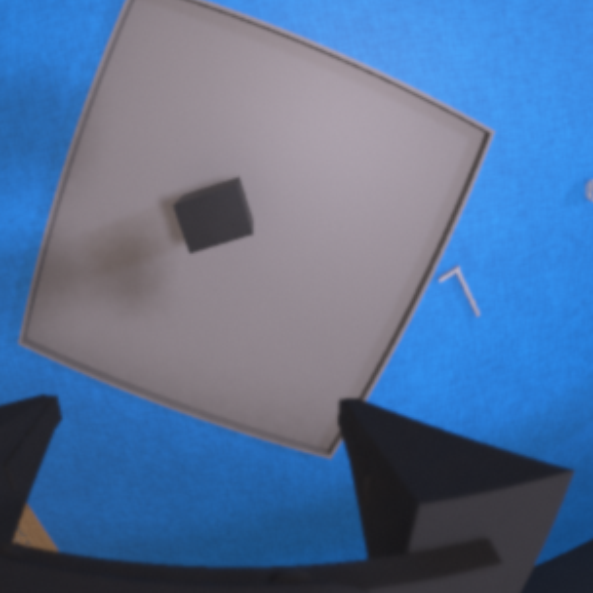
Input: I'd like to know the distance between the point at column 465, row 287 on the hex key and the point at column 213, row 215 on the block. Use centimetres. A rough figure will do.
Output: about 21 cm
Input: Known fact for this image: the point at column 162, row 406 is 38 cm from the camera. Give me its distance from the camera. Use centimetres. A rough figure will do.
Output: 38 cm
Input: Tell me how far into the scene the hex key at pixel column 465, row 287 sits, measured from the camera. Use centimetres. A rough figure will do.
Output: about 36 cm
